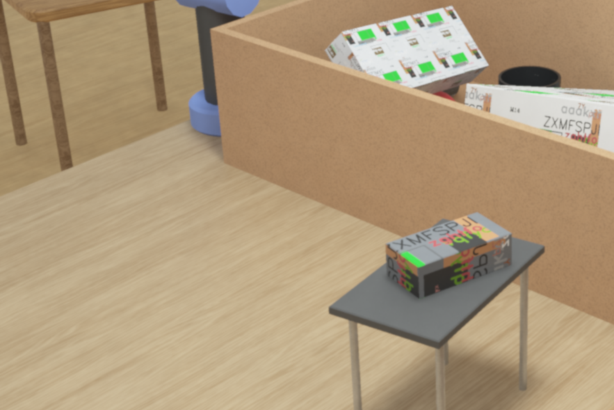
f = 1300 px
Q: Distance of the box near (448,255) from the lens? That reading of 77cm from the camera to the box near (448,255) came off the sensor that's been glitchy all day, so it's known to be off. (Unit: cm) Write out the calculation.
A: Real size ≈ 10.4 cm
Endpoints: (388, 276), (511, 234)
Size in pixels = sqrt((511 - 388)^2 + (276 - 234)^2) = 130 px
Depth = focal length * real size / size in pixels = 1300 * 10.4 / 130 = 104.0 cm
